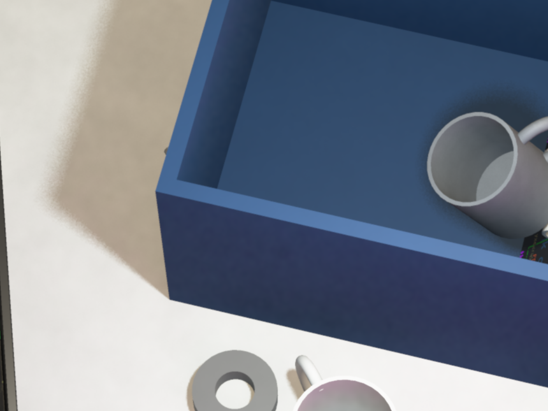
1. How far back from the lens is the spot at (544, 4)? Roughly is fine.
7 ft.
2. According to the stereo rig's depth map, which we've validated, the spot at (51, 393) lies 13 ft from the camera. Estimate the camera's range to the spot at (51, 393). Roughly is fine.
Using the given value, 13 ft.
